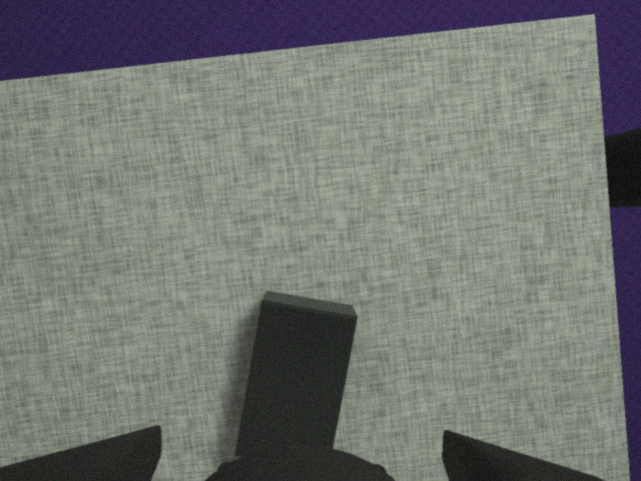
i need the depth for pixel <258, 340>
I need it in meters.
The z-distance from the camera to pixel <258, 340> is 0.205 m.
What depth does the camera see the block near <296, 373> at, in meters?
The camera is separated from the block near <296, 373> by 0.207 m.
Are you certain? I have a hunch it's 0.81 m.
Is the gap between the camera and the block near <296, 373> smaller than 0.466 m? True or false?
True
